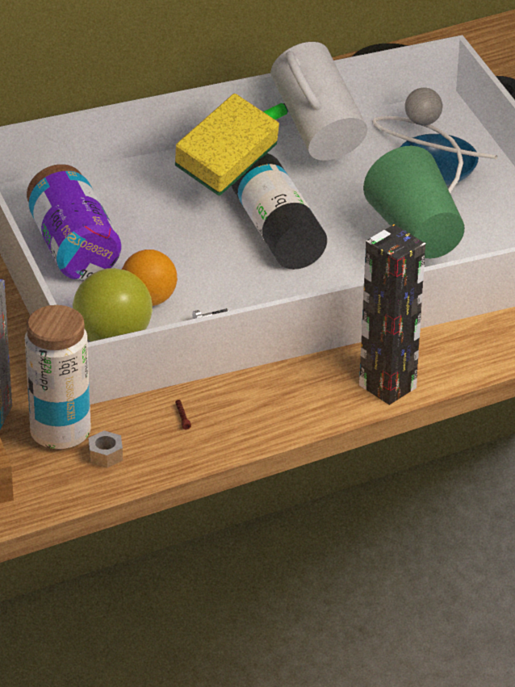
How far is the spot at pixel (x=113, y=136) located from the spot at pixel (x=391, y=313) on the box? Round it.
roughly 0.5 m
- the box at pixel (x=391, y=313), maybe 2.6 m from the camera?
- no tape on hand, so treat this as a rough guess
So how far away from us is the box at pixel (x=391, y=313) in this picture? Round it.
roughly 2.5 m
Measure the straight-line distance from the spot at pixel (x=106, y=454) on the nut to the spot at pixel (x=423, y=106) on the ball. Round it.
roughly 0.6 m
